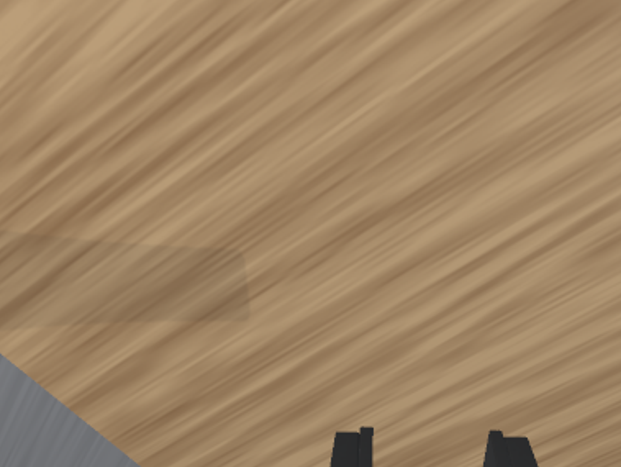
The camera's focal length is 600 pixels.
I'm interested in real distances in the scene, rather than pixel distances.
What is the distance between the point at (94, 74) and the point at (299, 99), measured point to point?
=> Roughly 3.9 cm in a straight line.
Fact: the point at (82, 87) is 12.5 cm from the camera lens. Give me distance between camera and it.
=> 12.5 cm.
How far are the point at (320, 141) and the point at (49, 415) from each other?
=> I get 10.7 cm.
